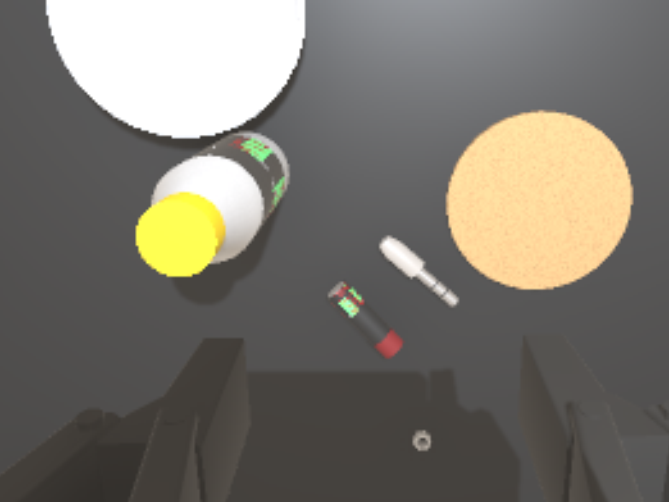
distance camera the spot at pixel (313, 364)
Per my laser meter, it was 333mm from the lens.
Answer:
333mm
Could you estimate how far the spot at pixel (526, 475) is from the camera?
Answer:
343mm
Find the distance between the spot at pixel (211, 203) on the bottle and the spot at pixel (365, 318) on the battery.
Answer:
121mm
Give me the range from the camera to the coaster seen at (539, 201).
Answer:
289mm
